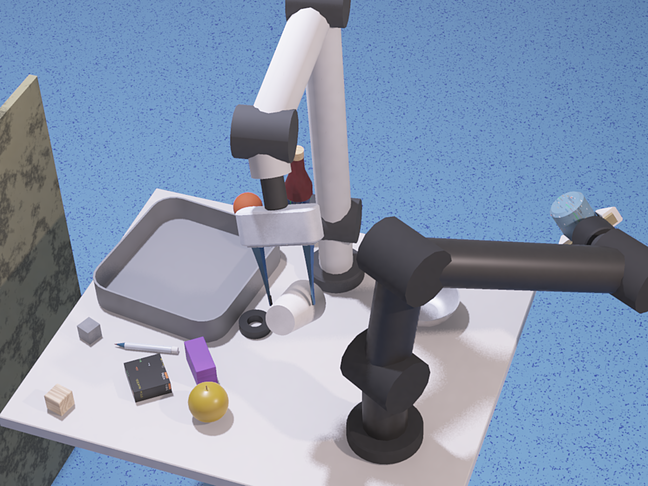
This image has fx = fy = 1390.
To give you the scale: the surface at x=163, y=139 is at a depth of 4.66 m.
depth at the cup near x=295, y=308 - 2.38 m
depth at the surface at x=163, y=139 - 4.66 m
